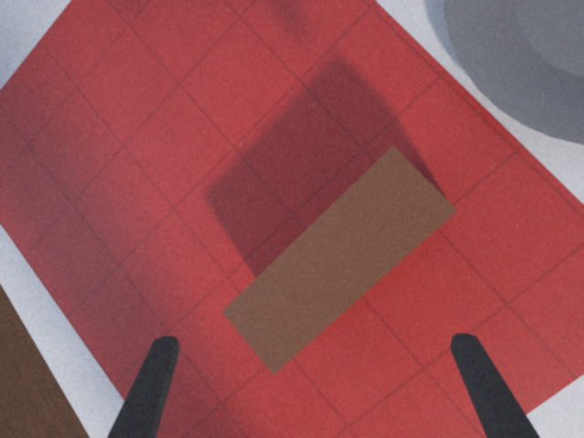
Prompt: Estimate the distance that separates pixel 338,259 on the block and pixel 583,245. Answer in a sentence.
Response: The vector from pixel 338,259 on the block to pixel 583,245 has a length of 11.7 cm.

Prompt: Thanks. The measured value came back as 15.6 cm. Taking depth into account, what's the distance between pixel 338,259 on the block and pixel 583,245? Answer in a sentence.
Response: Going straight from pixel 338,259 on the block to pixel 583,245 covers 15.6 cm.

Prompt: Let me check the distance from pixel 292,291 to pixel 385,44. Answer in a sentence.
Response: The straight-line distance between pixel 292,291 and pixel 385,44 is 18.2 cm.

